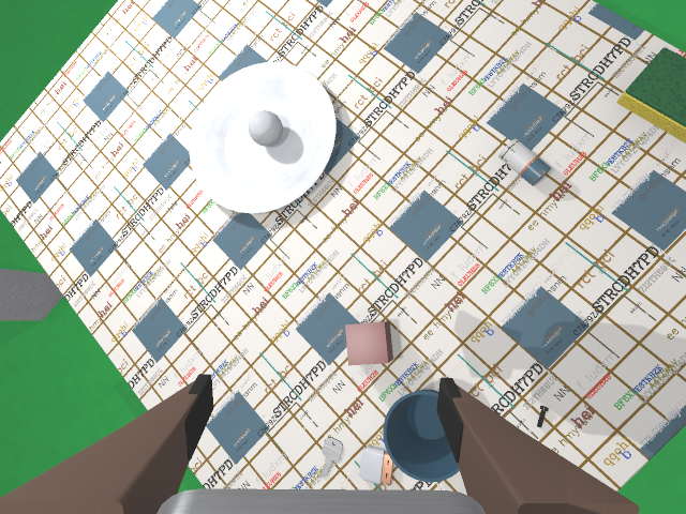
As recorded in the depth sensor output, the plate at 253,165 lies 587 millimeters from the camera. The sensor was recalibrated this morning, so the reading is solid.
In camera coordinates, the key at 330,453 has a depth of 503 millimeters.
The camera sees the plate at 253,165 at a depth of 587 millimeters.
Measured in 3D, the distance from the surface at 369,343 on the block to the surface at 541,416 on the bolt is 207 millimeters.
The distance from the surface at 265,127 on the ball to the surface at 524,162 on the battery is 329 millimeters.
